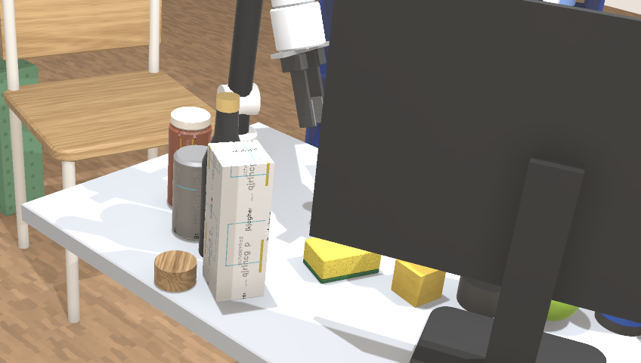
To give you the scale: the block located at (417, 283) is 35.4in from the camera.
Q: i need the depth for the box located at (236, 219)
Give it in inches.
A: about 33.4in
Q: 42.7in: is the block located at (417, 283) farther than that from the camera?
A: no
